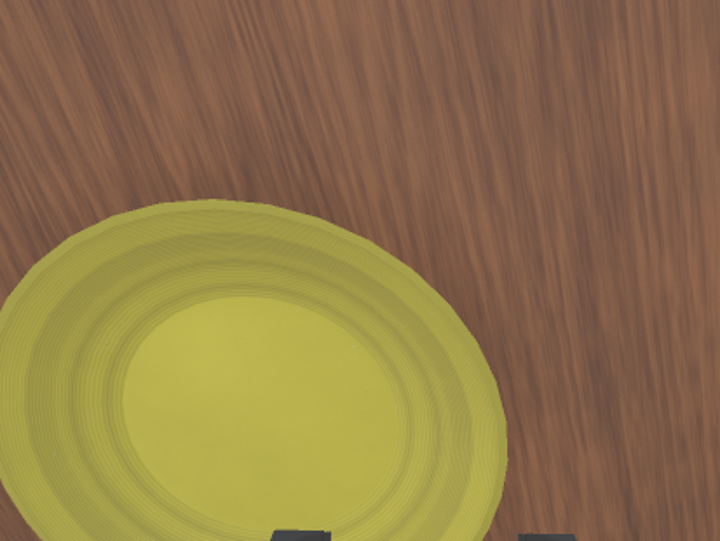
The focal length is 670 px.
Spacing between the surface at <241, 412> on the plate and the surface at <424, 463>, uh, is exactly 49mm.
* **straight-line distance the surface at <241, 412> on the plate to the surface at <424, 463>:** 49mm.
